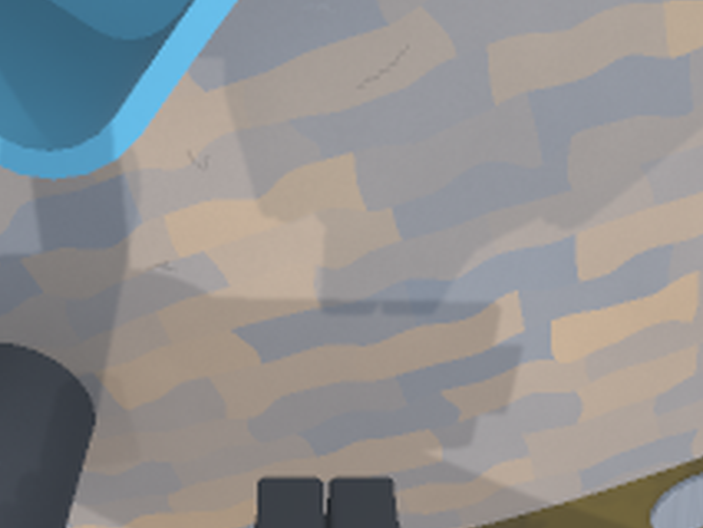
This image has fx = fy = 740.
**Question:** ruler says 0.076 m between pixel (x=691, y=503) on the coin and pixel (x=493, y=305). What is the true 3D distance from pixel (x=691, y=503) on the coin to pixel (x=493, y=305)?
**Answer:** 0.076 m

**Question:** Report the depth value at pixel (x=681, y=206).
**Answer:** ~0.1 m

